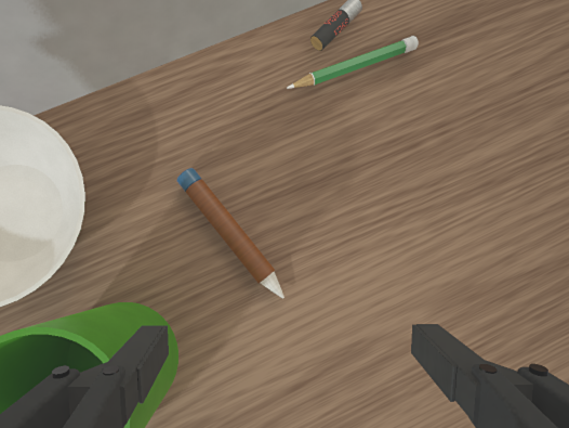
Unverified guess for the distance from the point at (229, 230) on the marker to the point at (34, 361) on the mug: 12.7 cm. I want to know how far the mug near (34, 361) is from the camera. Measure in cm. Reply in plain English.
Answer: The distance between the lens and the mug near (34, 361) is 20.5 cm.
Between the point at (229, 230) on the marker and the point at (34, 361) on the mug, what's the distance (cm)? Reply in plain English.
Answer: The distance from the point at (229, 230) on the marker to the point at (34, 361) on the mug is 14.7 cm.
